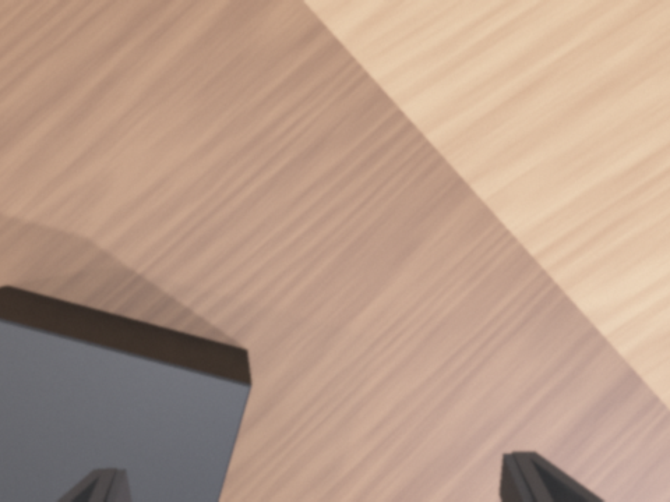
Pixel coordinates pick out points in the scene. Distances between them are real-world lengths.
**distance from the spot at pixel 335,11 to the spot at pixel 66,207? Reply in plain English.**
Measured in 3D, the distance from the spot at pixel 335,11 to the spot at pixel 66,207 is 13 centimetres.

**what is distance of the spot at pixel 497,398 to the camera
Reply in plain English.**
The depth of the spot at pixel 497,398 is 28 centimetres.

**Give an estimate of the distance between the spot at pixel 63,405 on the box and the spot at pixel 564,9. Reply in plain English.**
A string stretched from the spot at pixel 63,405 on the box to the spot at pixel 564,9 would measure 25 centimetres.

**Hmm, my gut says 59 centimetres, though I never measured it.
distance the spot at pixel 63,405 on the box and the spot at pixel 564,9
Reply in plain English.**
Measured point to point, the spot at pixel 63,405 on the box and the spot at pixel 564,9 are 25 centimetres apart.

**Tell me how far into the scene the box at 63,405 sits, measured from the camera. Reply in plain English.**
The box at 63,405 has a depth from the camera of 19 centimetres.

